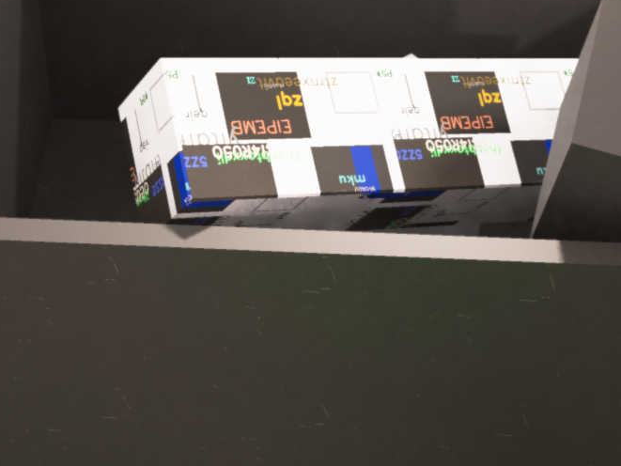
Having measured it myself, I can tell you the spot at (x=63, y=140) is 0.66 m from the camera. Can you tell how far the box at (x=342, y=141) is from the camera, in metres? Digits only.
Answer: 0.488
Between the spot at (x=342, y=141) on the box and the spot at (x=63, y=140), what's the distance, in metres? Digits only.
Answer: 0.208
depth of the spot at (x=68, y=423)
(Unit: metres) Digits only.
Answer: 0.513
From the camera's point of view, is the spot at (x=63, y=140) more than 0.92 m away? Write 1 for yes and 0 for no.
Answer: 0
